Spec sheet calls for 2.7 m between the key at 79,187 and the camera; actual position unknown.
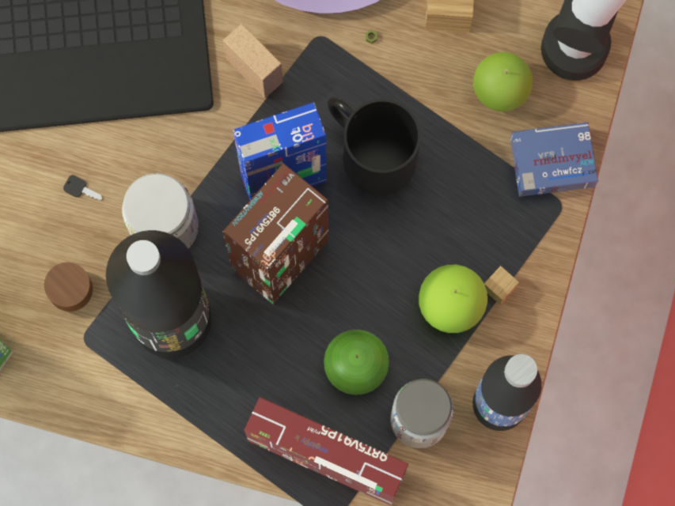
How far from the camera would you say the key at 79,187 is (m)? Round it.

2 m or so.

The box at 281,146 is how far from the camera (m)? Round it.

1.8 m, roughly.

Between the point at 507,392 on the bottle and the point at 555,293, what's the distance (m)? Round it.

I'd say 0.2 m.

